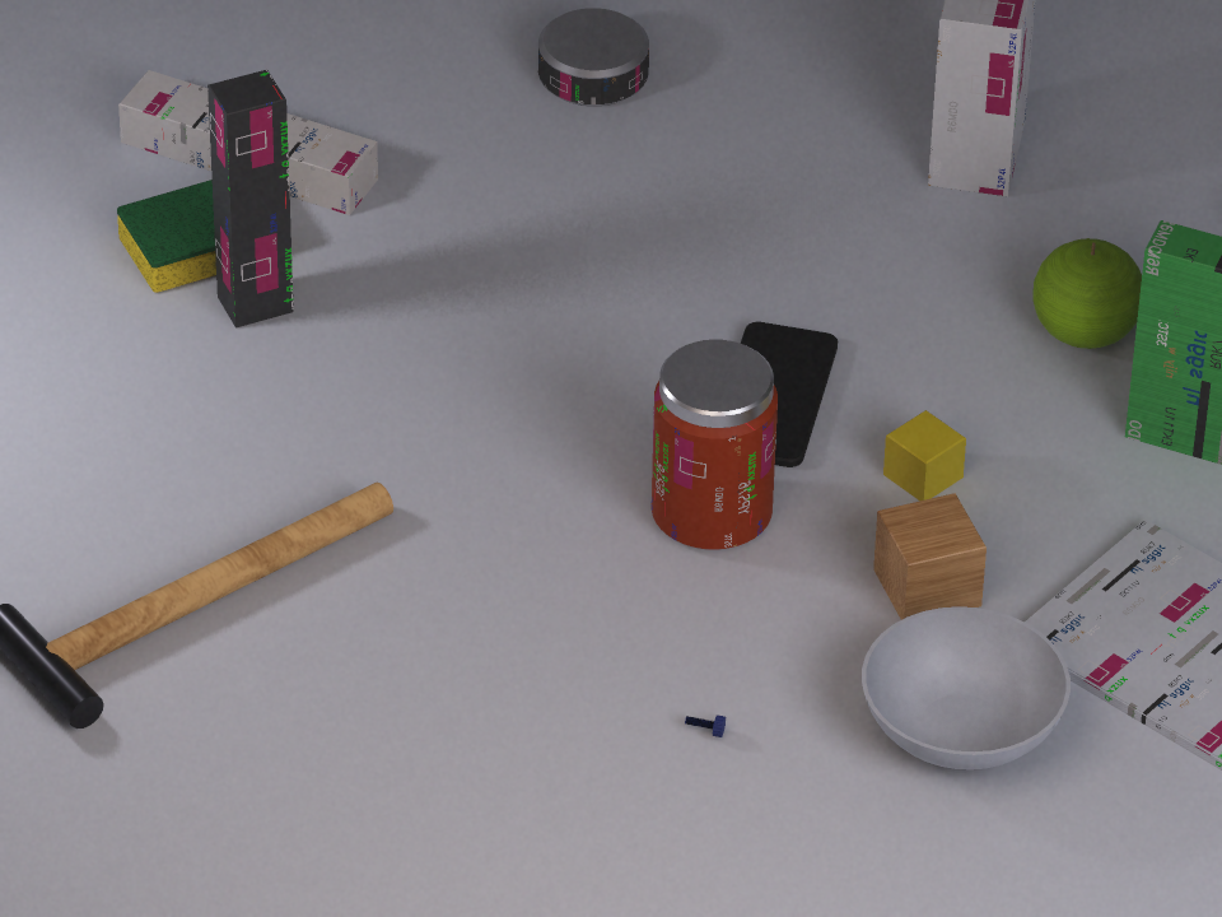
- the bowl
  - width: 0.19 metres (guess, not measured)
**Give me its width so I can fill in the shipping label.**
0.14 metres

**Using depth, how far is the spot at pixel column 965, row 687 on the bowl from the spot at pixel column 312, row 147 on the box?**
0.7 metres

